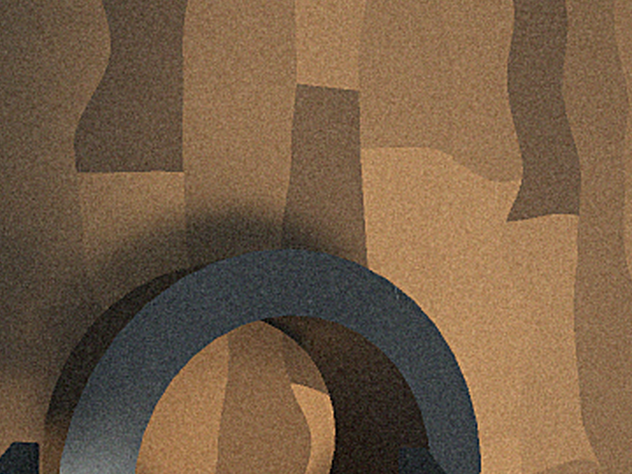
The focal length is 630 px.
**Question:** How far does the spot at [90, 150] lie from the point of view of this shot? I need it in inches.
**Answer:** 7 in

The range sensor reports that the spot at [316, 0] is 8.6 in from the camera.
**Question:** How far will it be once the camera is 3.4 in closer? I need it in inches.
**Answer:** 5.2 in

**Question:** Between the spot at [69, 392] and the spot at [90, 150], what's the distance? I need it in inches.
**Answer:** 2.9 in

